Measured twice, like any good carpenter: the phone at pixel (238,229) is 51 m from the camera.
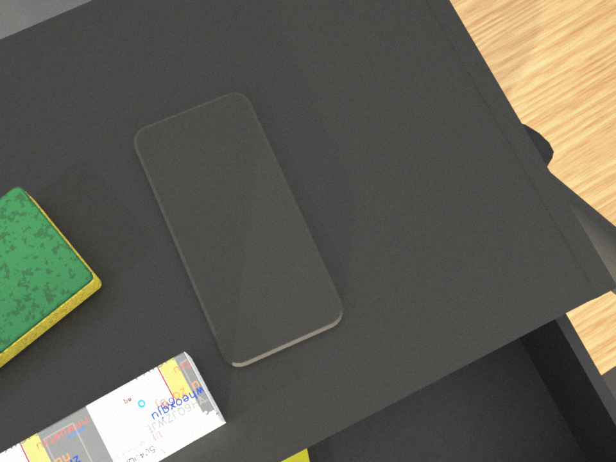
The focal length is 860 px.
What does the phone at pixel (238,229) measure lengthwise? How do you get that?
51 m can't be right, so I'll go by the picture.
Depth ≈ 50.9 cm
Endpoints: (188, 110), (289, 346)
Span in the image = √((289 − 188)² + (346 − 110)²) = 257 px
Physical span = depth × span in the image ÷ focal length = 50.9 × 257 ÷ 860 = 15.2 cm
